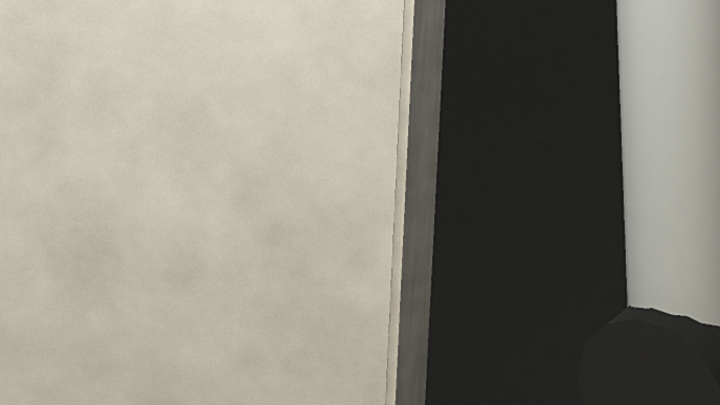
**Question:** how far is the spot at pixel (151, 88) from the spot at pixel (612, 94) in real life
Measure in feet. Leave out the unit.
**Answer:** 3.5

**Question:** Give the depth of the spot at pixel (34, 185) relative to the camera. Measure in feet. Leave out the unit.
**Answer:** 8.5

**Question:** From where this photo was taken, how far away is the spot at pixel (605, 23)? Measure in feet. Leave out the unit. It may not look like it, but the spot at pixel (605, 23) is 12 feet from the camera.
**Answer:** 12

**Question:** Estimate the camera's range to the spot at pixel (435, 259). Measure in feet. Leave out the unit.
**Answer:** 11

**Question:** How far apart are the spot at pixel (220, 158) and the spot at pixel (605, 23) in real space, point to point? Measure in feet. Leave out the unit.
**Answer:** 3.7

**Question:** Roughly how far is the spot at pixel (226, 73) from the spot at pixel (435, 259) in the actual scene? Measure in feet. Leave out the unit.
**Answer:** 2.7

